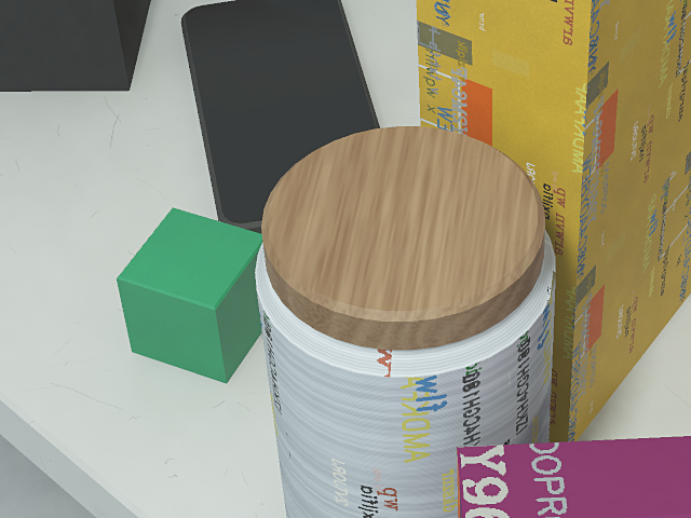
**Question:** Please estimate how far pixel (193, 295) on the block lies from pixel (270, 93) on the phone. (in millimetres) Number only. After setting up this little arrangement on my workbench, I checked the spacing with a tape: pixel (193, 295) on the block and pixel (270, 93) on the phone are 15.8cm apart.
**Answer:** 158

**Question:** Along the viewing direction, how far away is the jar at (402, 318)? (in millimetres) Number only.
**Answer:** 473

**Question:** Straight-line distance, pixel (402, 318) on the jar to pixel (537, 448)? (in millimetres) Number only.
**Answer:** 56

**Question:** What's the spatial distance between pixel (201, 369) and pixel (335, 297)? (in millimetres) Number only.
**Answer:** 177

